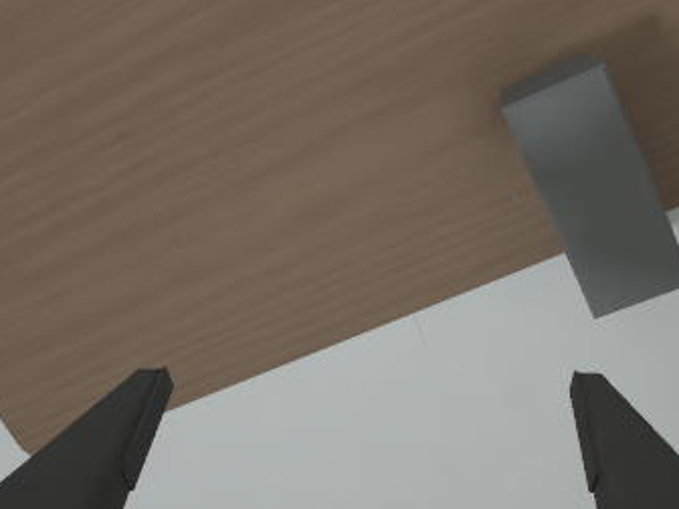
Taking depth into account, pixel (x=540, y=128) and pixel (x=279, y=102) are 11 cm apart.
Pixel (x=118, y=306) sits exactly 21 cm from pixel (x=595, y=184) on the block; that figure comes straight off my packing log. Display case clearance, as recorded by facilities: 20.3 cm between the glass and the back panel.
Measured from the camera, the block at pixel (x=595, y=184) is 17.8 cm away.
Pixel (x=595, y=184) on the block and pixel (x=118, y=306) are 21 cm apart.
